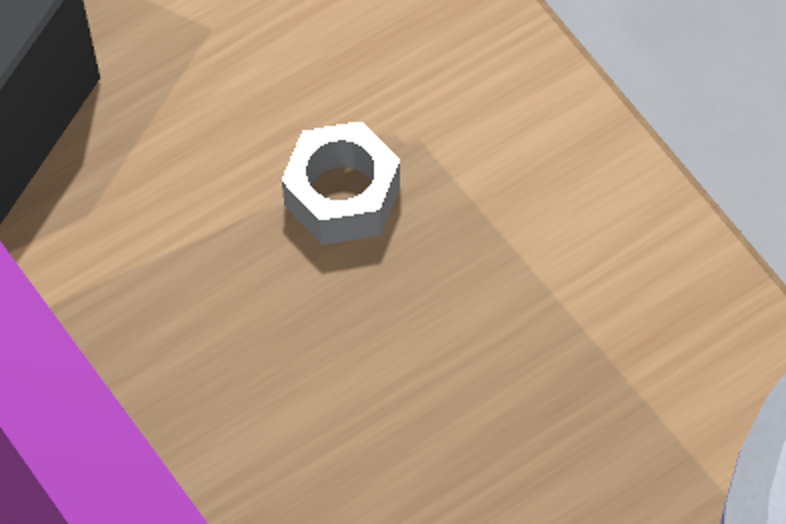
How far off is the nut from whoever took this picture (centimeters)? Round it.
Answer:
That's 40 cm.
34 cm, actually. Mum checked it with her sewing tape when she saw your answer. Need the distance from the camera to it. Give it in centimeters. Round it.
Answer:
The camera is 34 cm from the nut.
